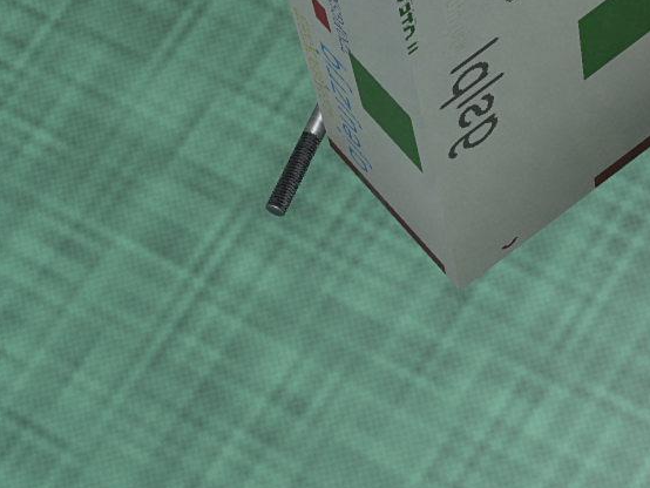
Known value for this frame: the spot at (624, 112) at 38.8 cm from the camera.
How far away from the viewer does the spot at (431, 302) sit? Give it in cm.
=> 39.8 cm.
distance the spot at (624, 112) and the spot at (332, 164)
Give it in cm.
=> 4.6 cm.
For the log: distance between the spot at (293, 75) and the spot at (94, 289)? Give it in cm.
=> 4.4 cm.
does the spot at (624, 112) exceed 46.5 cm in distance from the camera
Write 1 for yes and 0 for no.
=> 0
